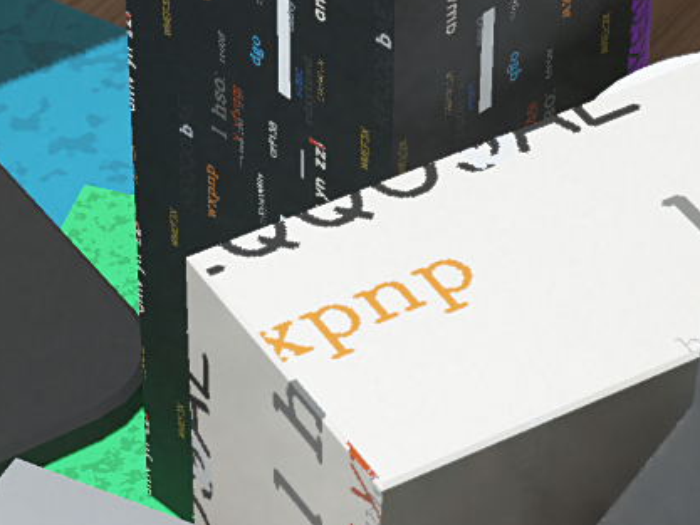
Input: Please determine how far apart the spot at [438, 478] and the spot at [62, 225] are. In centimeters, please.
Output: Close to 36.6 centimeters.
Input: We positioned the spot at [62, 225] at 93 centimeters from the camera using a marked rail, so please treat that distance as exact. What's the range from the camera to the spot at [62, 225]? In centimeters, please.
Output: 93 centimeters, as you mentioned.
